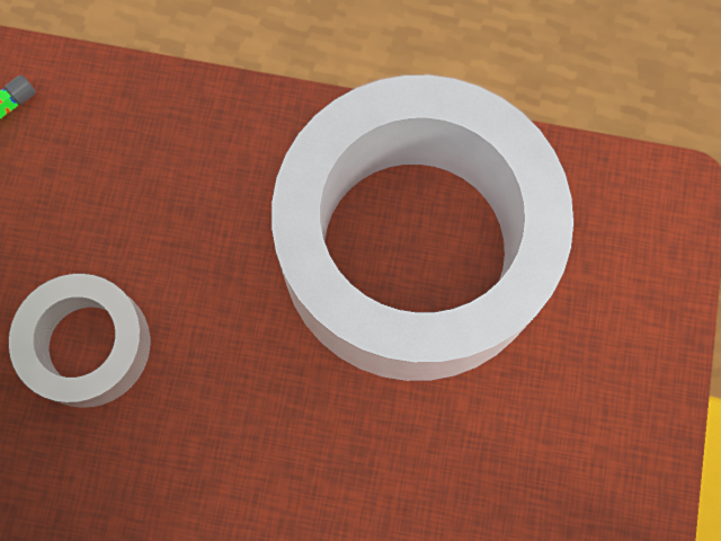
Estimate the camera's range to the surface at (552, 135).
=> 39.6 cm
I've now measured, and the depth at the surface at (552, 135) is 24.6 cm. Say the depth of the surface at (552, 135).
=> 24.6 cm
